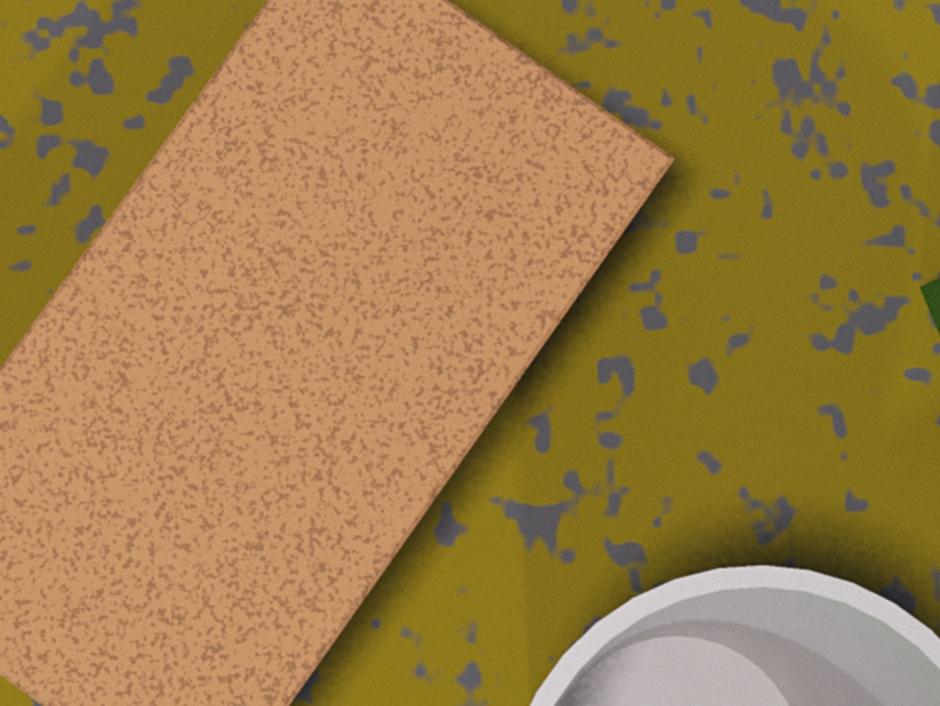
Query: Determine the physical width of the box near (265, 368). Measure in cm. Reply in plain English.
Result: Width-wise, the box near (265, 368) comes in at 7 cm.
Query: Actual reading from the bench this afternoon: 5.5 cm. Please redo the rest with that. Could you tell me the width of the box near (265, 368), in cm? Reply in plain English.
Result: The width of the box near (265, 368) is 5.5 cm.
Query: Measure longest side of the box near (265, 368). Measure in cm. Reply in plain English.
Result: The longest visible dimension of the box near (265, 368) is 10.4 cm.
